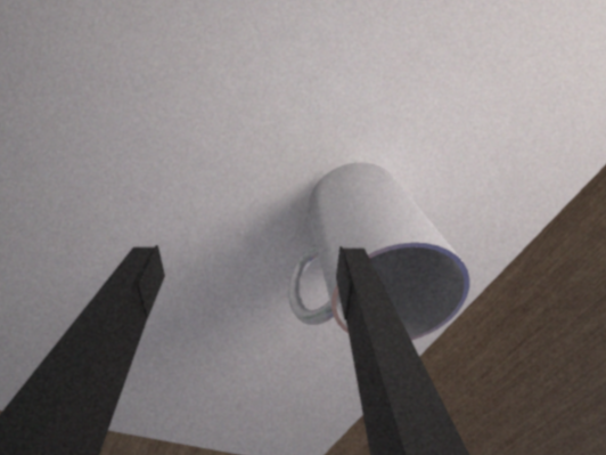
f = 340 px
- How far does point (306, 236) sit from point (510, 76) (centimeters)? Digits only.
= 19.4
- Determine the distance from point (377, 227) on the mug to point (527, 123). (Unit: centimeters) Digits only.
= 16.8
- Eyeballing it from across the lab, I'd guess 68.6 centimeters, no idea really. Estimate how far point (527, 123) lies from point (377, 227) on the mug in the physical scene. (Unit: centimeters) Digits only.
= 16.8
